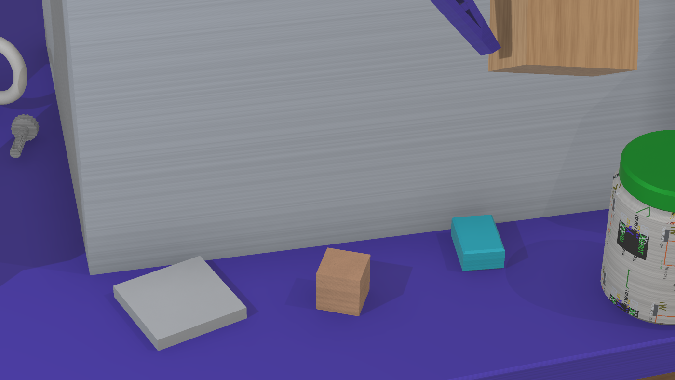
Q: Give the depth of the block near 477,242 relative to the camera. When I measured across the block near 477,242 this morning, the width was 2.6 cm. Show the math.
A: Physical size ≈ 2.6 cm (your figure)
Opposite edges: (454, 244), (501, 241)
Size in pixels = √((501 - 454)² + (244 - 241)²) = 47 px
Focal length ≈ 1780 px
Distance from the camera = focal length · physical size / size in pixels = 1780 · 2.6 / 47 = 98.5 cm
